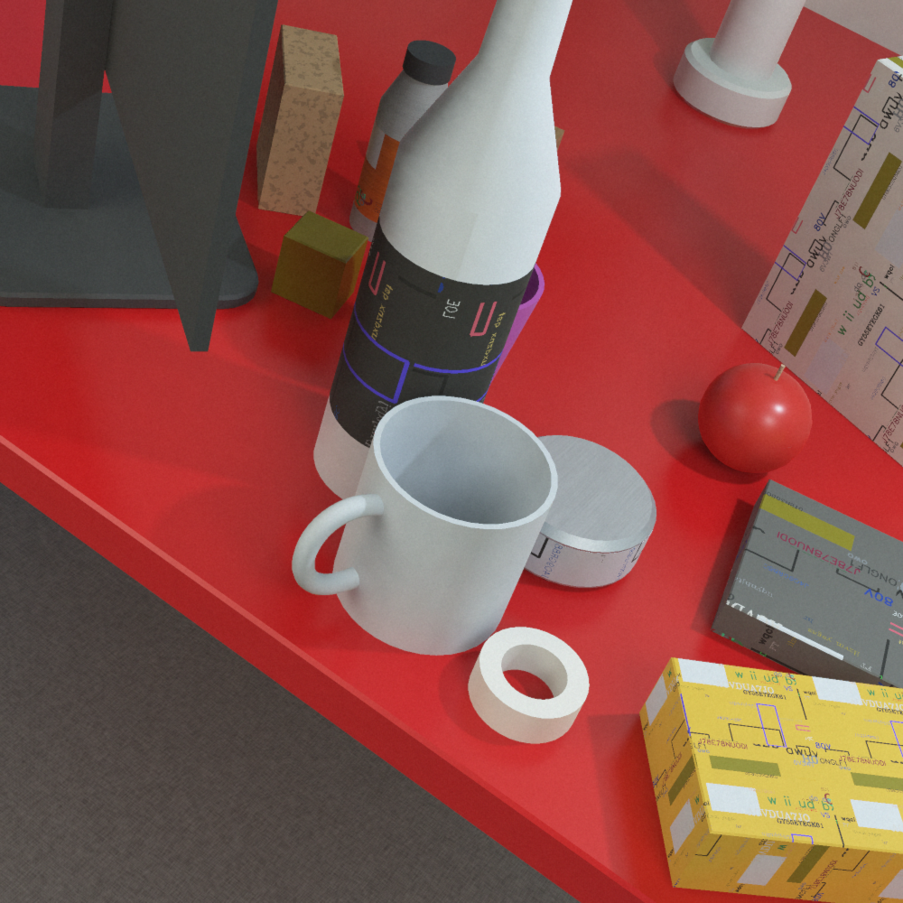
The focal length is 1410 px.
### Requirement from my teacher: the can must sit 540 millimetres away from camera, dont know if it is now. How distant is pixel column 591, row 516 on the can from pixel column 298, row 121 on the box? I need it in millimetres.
321 millimetres.

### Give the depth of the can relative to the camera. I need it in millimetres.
714 millimetres.

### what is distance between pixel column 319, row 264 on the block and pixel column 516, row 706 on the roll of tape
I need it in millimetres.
307 millimetres.

